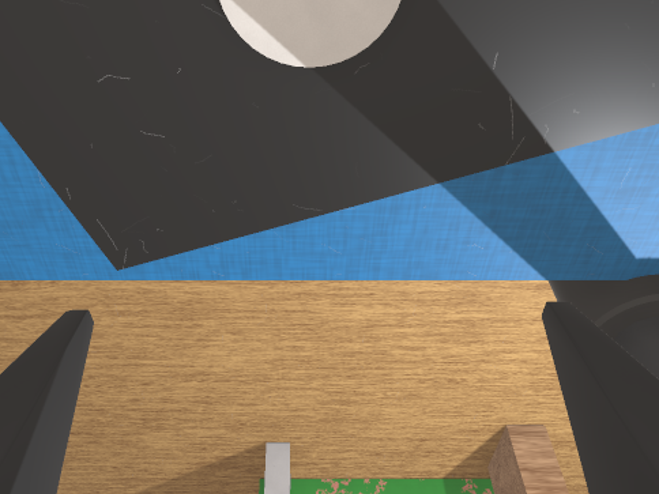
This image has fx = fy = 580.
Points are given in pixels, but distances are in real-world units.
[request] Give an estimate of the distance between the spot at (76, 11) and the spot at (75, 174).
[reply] about 9.8 cm
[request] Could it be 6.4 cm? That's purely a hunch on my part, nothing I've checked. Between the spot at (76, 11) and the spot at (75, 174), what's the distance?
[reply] about 9.8 cm
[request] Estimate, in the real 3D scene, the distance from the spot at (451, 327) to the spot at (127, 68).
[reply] about 120.5 cm
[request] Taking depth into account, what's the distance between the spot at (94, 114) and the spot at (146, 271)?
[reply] about 12 cm
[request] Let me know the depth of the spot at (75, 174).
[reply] about 33.4 cm
